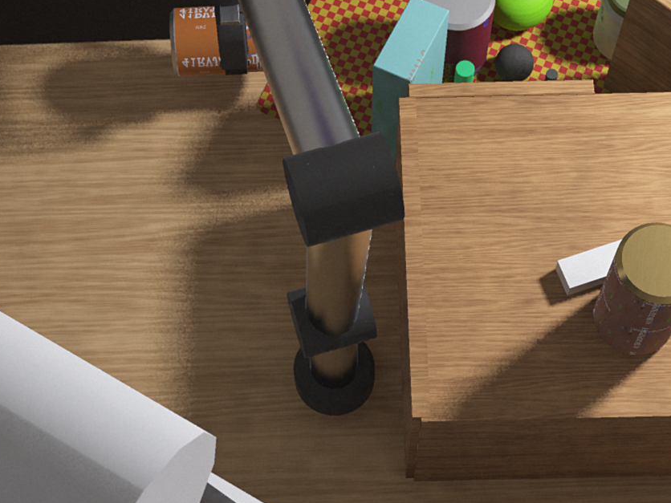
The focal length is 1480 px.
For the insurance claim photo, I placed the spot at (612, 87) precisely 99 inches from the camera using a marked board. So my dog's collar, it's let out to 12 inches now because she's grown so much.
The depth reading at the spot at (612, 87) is 99 inches.
